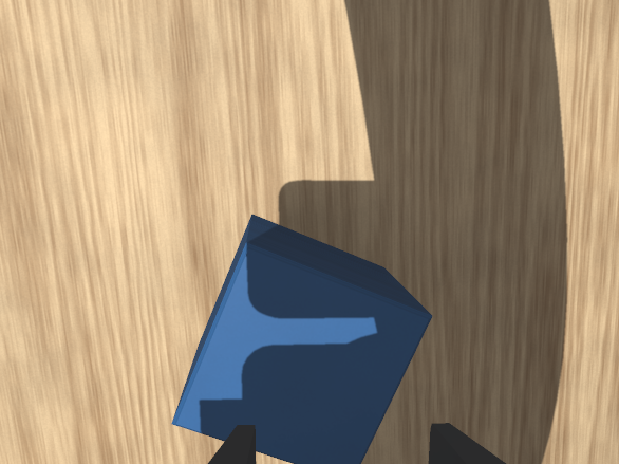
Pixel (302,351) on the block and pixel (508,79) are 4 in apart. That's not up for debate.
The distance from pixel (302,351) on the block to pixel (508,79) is 4 in.
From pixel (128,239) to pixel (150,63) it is 2 in.
